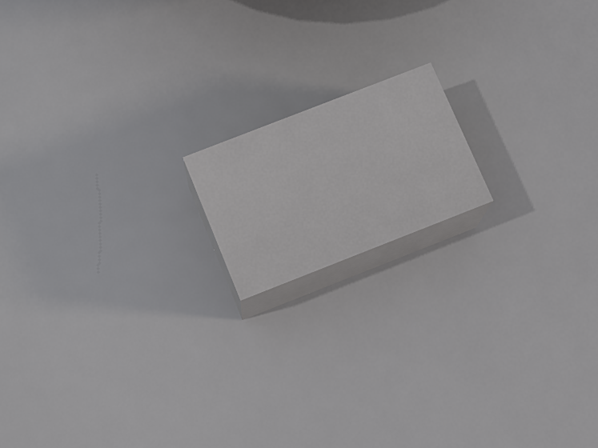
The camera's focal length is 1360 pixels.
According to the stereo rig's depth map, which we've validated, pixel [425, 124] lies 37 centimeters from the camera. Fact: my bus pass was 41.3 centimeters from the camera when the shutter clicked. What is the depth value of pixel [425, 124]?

37 centimeters

